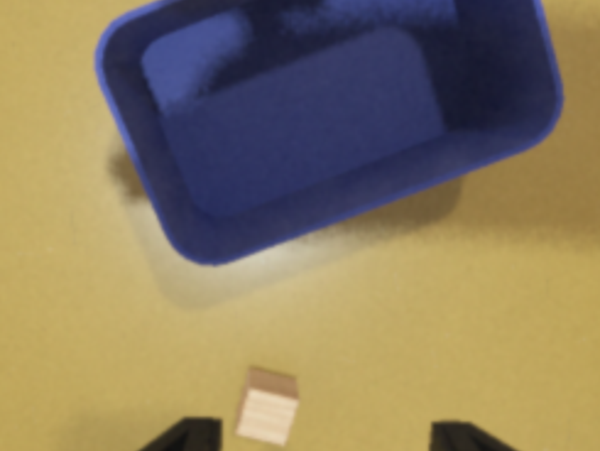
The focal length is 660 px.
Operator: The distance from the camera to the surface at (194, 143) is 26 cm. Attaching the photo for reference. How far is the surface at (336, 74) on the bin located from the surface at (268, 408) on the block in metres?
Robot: 0.135 m
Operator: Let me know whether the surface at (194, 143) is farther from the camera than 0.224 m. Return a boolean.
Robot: True
